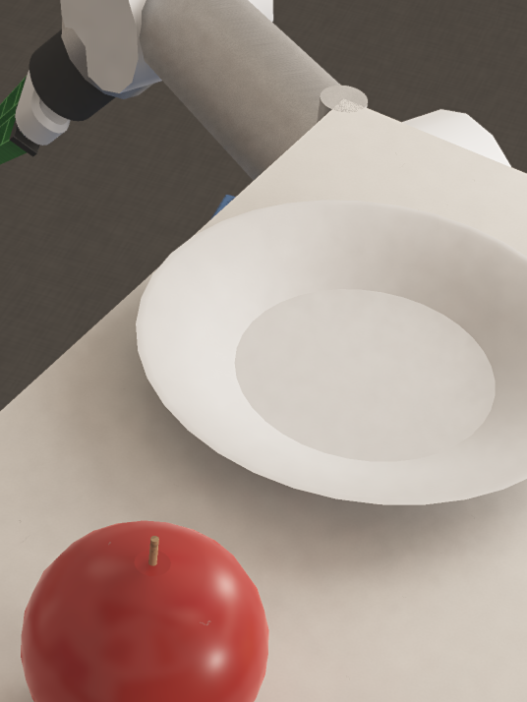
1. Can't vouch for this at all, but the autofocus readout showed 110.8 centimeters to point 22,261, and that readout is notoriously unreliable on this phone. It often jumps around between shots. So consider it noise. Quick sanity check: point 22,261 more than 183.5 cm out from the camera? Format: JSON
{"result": true}
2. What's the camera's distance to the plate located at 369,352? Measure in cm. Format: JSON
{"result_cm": 86.8}
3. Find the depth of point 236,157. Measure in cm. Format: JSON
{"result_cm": 141}
